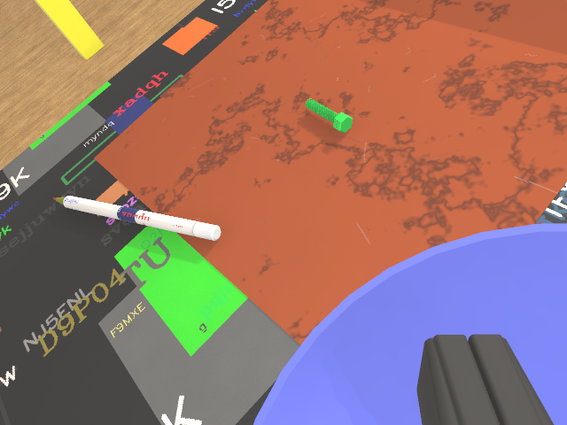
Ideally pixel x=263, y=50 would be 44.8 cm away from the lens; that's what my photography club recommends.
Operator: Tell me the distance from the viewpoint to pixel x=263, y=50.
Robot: Close to 33.2 cm.
